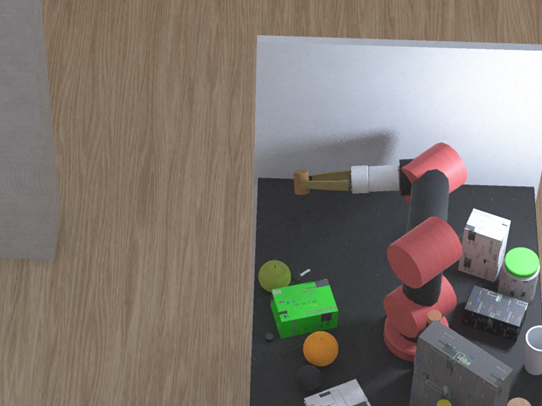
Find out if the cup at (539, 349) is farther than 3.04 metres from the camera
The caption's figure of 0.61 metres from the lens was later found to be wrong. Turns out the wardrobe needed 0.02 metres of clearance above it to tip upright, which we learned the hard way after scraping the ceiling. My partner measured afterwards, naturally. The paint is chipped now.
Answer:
yep
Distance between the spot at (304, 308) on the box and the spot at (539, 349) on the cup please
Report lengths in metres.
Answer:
0.53
